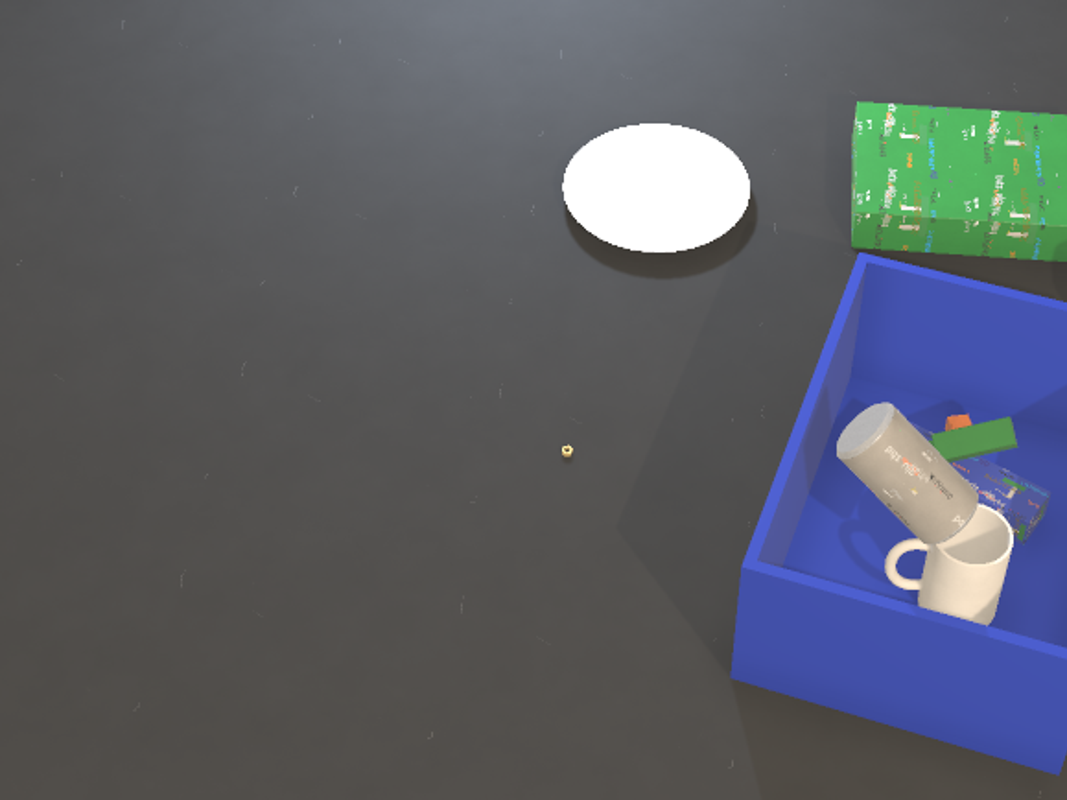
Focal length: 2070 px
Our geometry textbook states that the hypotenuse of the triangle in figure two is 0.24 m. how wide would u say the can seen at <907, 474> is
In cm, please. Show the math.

Distance from the camera ~ 180.6 cm
Edge pixels: (881, 500), (933, 448)
Span in the image = sqrt((933 - 881)**2 + (500 - 448)**2) = 74 px
Physical span = distance from the camera * span in the image / focal length = 180.6 * 74 / 2070 = 6.5 cm
